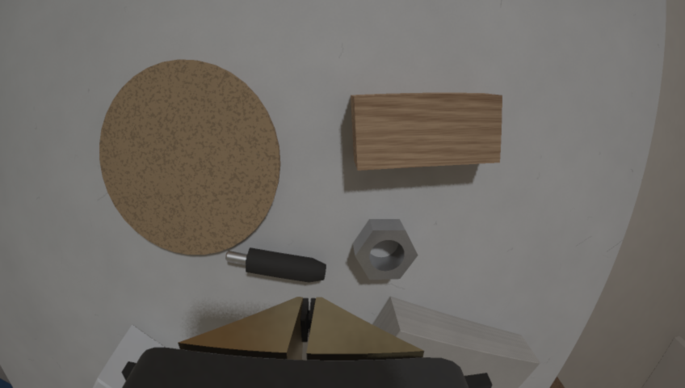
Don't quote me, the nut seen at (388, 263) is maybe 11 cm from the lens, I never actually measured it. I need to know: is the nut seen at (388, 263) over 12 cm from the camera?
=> Yep.
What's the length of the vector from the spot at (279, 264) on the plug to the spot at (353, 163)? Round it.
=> It comes to 6 cm.
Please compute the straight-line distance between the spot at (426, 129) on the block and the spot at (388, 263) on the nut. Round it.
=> Just about 7 cm.
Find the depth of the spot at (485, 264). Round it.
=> Close to 18 cm.
